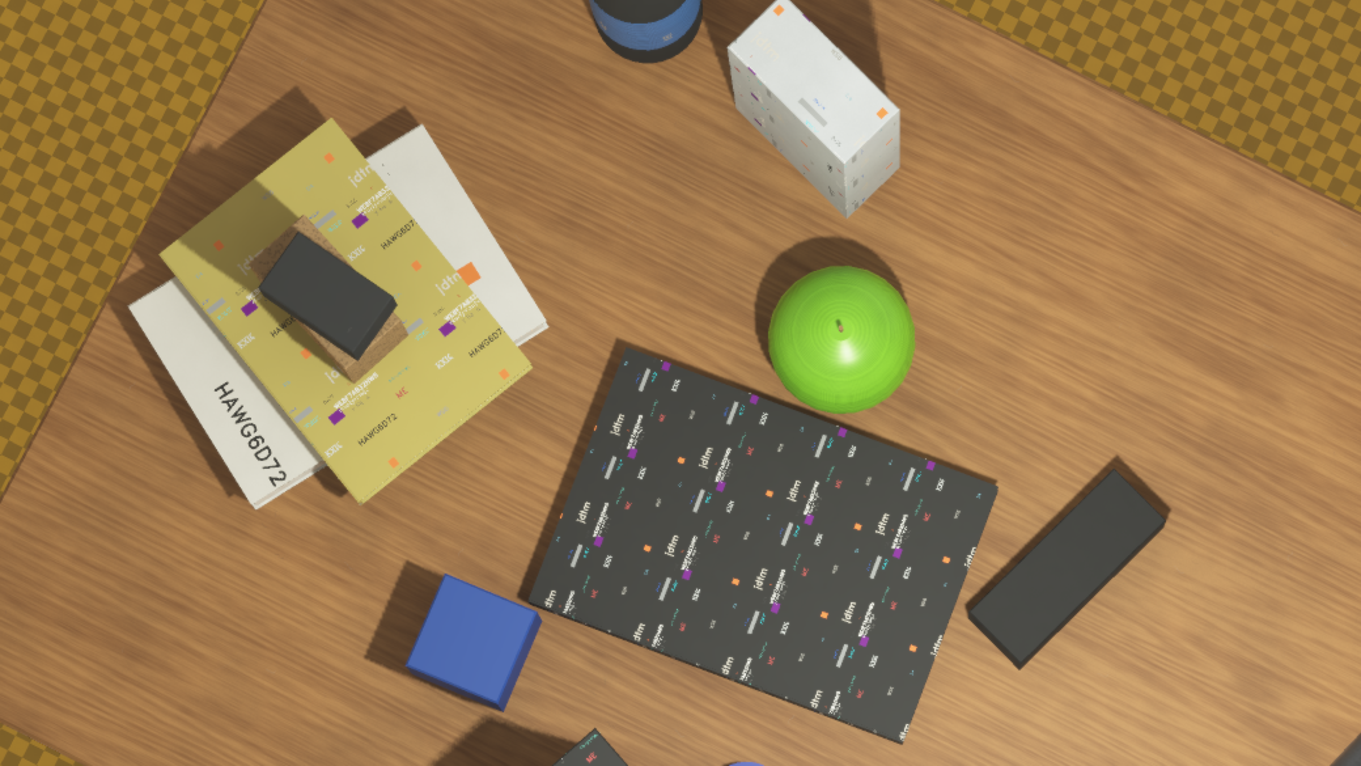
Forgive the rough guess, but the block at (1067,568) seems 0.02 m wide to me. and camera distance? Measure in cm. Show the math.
Physical size ≈ 4.1 cm
Opposite edges: (1040, 542), (1093, 596)
Size in pixels = √((1093 − 1040)² + (596 − 542)²) = 76 px
Focal length ≈ 6580 px
Distance = focal length × physical size / size in pixels = 6580 × 4.1 / 76 = 355.0 cm
